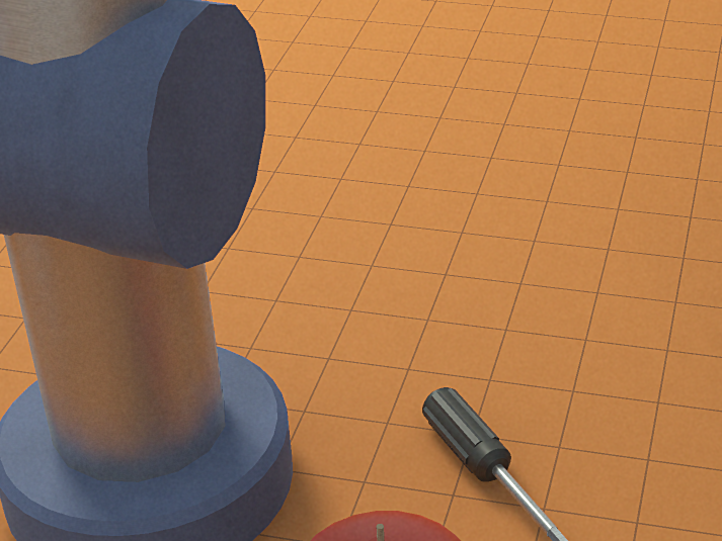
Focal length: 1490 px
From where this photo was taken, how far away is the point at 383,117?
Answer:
The point at 383,117 sits about 88.7 centimeters away.
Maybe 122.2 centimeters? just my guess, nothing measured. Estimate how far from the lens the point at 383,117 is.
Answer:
Somewhere near 88.7 centimeters.
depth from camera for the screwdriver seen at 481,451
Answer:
Estimated at 62 centimeters.
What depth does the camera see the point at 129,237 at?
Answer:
Looks like 50 centimeters.
